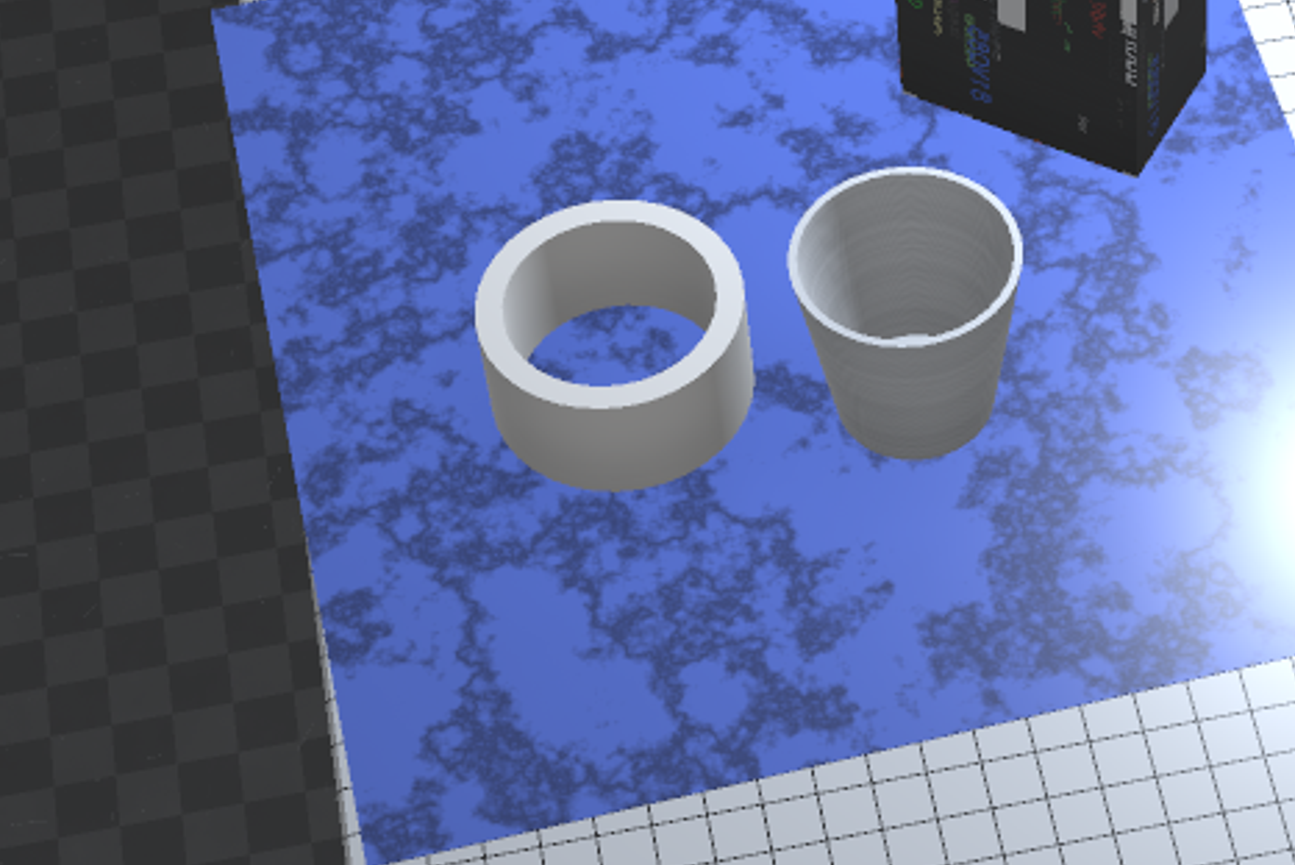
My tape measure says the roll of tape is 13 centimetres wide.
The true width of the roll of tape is 13 centimetres.
